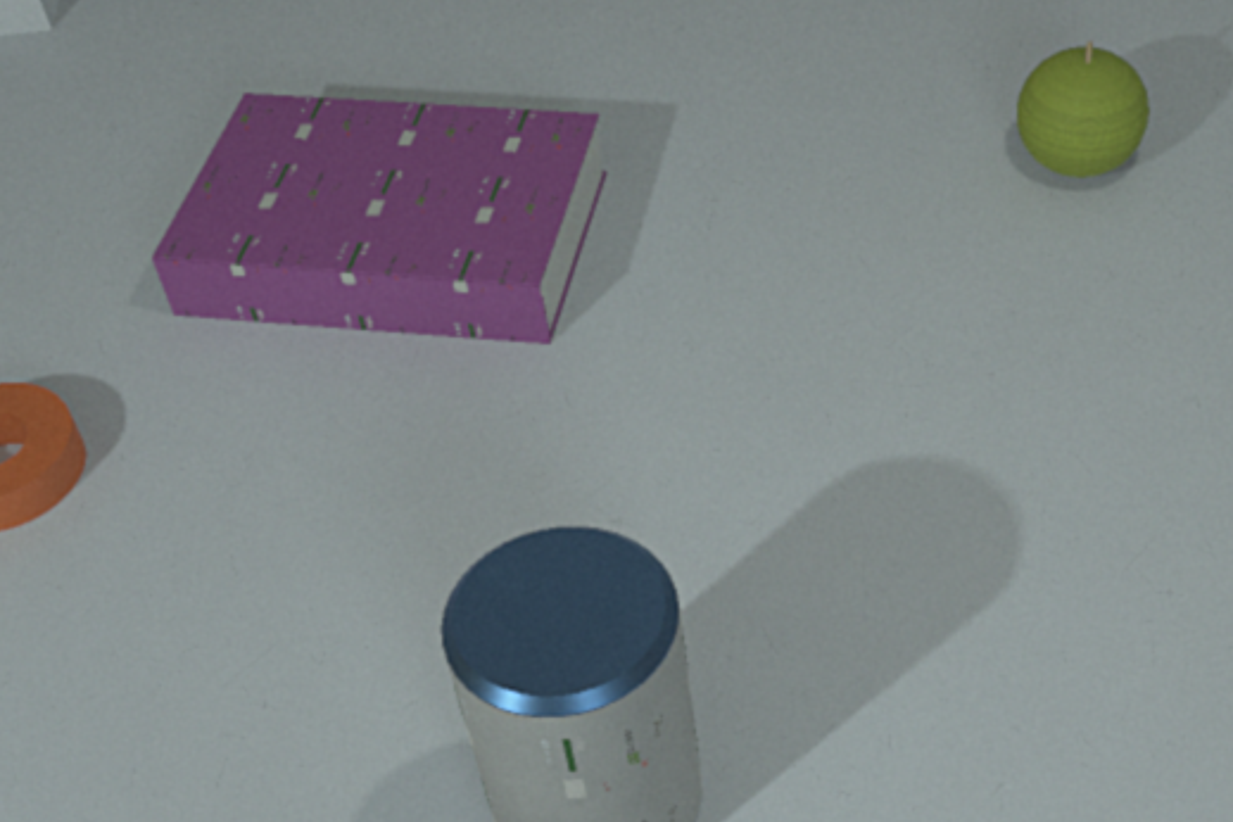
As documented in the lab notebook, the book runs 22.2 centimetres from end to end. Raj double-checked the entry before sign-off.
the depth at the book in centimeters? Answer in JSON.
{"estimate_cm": 98.3}
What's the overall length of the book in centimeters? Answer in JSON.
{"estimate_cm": 22.2}
